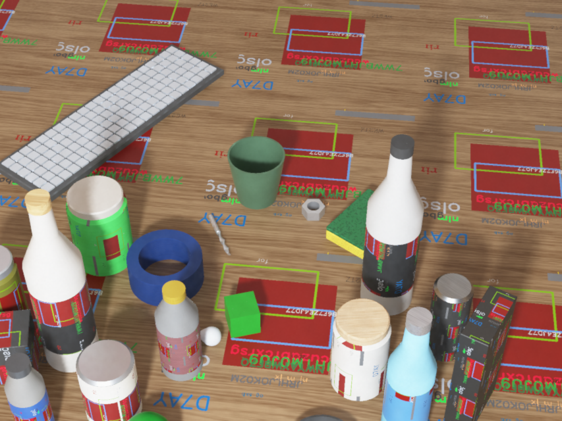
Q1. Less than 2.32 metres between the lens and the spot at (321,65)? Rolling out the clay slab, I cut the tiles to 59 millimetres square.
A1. yes

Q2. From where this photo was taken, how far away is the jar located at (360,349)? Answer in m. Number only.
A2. 1.31

